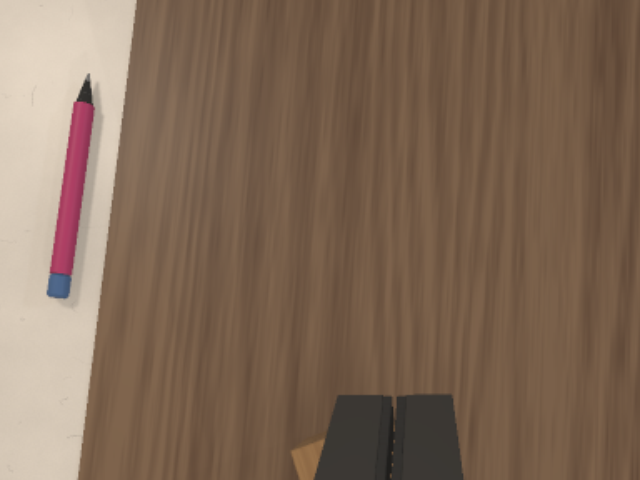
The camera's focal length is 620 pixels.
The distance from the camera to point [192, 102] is 12 in.
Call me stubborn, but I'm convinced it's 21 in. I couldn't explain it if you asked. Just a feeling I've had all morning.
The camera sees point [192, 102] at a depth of 12 in.
